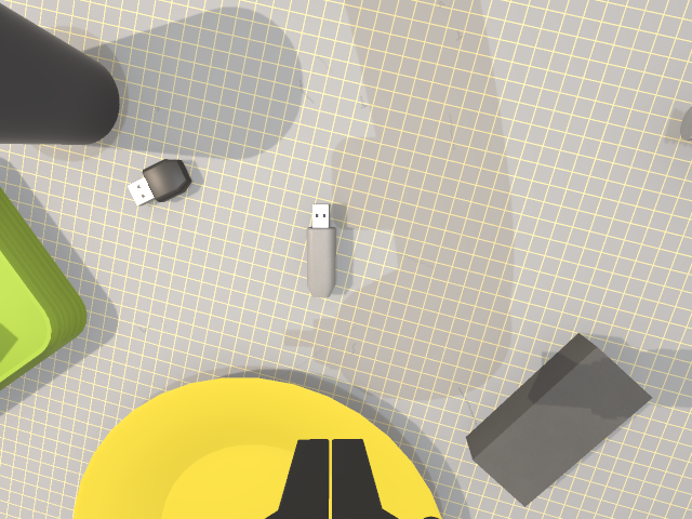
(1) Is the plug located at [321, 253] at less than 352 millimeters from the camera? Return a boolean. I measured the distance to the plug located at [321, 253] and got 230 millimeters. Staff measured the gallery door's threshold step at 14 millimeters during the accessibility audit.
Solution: True.
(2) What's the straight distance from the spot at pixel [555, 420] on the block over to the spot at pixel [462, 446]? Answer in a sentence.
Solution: I get 54 millimeters.
